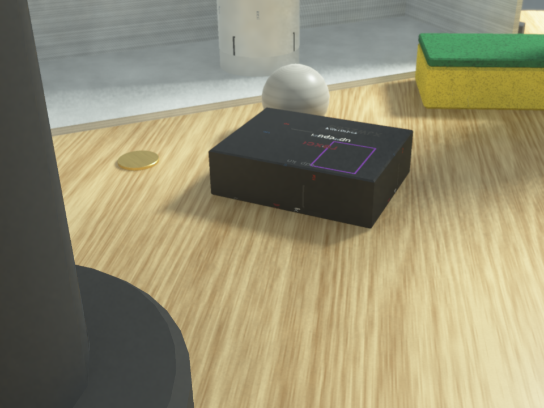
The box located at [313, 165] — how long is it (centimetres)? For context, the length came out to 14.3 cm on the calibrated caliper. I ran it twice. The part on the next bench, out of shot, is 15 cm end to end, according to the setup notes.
14.3 cm

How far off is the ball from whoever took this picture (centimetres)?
~56.4 cm

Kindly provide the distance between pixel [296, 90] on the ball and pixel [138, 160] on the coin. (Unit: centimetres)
~14 cm

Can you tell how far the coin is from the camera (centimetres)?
~54.9 cm

